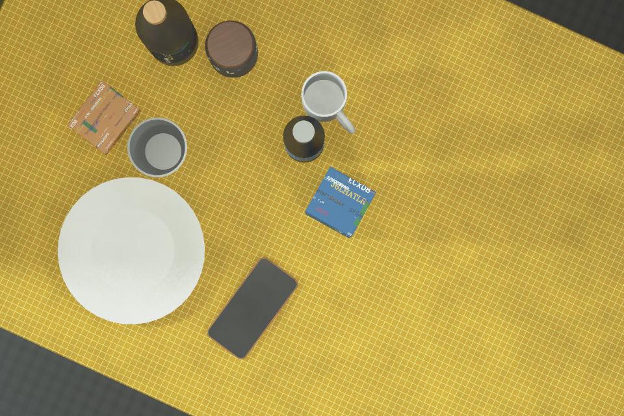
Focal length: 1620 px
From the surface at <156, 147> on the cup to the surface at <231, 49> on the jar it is 21 centimeters.
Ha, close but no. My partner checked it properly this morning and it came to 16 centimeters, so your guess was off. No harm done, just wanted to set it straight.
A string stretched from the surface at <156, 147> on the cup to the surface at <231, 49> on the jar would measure 16 centimeters.
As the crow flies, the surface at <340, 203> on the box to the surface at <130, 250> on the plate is 28 centimeters.
